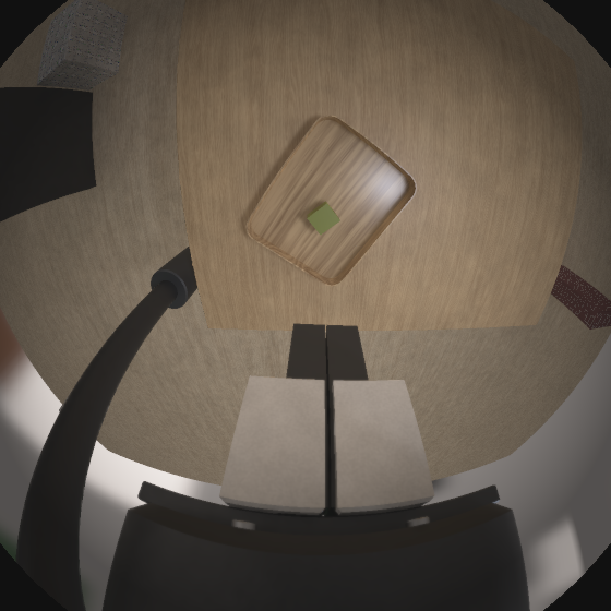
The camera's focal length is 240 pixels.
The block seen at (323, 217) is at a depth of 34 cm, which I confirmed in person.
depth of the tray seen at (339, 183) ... 34 cm
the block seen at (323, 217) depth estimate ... 34 cm
